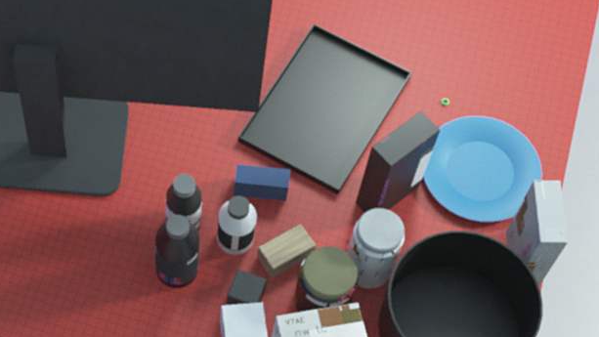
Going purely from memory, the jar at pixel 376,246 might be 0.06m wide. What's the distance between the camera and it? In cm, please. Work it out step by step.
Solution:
Physical span ≈ 6.3 cm
Endpoints: (351, 240), (396, 255)
Span in pixels = √((396 − 351)² + (255 − 240)²) = 47 px
Focal length ≈ 1380 px
Distance = focal length × physical span / span in pixels = 1380 × 6.3 / 47 = 185.0 cm
